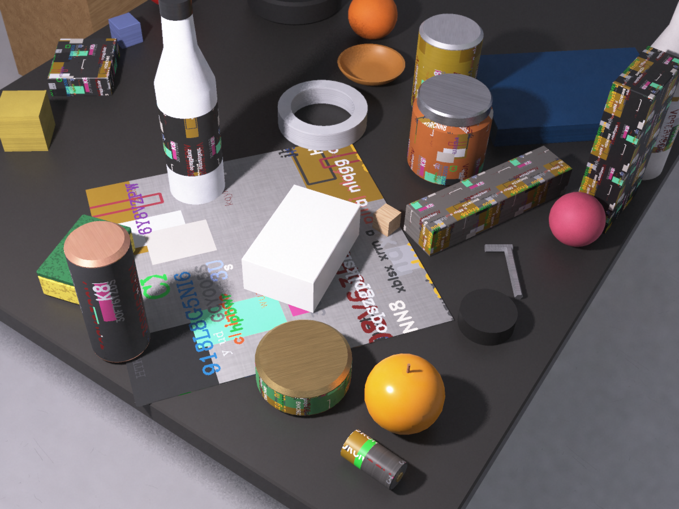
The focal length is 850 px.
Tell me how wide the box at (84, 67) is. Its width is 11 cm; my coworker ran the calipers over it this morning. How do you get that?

Actual size = 11.0 cm, as given
There's nothing to calculate: the width is 11.0 cm.
